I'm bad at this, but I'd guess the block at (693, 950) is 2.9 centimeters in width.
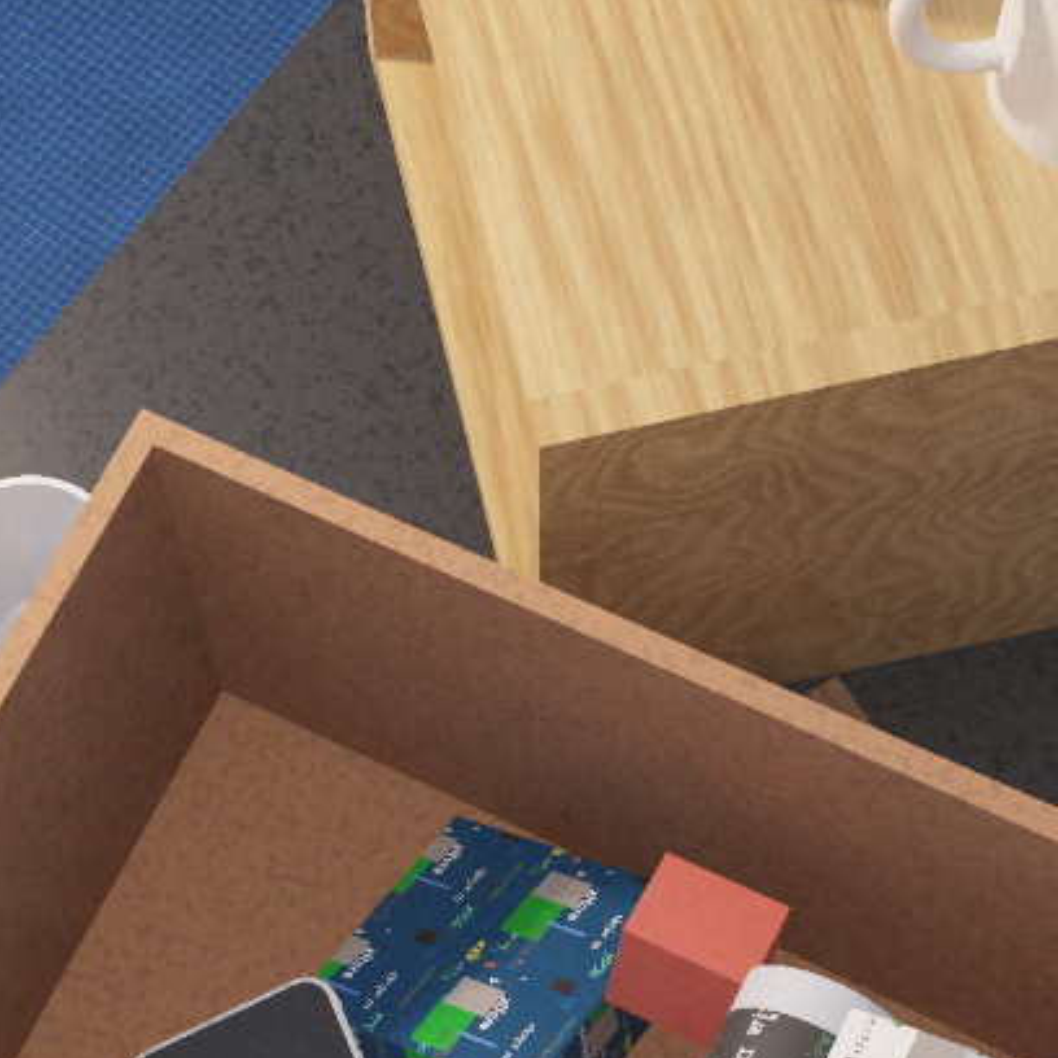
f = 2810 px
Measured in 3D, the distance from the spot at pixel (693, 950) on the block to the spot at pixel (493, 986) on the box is 7.7 centimeters.
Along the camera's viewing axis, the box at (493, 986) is 93 centimeters out.
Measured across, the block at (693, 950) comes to 3.9 centimeters.
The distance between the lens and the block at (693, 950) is 88.3 centimeters.
